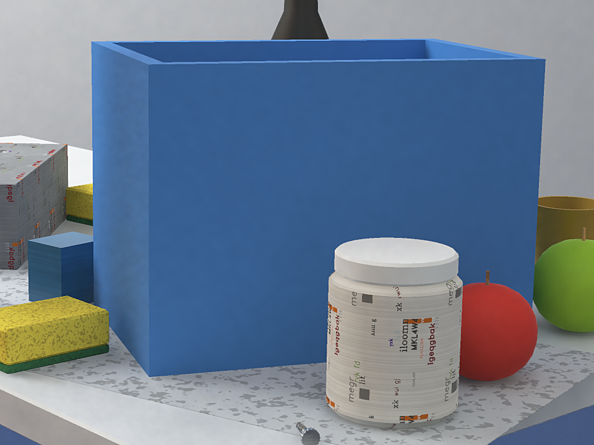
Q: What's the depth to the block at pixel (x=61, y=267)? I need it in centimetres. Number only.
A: 117.2
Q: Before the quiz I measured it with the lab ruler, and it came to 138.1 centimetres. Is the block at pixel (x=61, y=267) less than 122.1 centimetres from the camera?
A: Nope
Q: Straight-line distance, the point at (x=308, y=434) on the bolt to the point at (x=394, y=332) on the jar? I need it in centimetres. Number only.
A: 9.9
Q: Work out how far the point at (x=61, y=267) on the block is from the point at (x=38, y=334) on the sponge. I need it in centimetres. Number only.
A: 18.9
